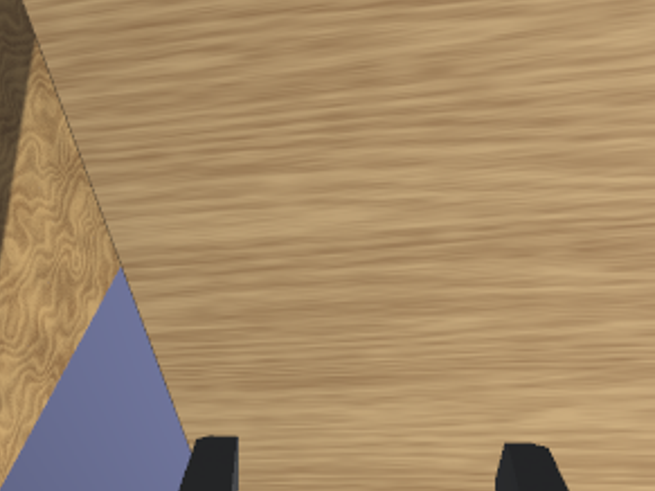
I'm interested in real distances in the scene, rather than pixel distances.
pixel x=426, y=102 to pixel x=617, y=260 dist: 14 cm
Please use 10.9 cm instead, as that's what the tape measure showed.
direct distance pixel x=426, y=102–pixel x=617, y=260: 10.9 cm
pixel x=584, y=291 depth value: 37 cm
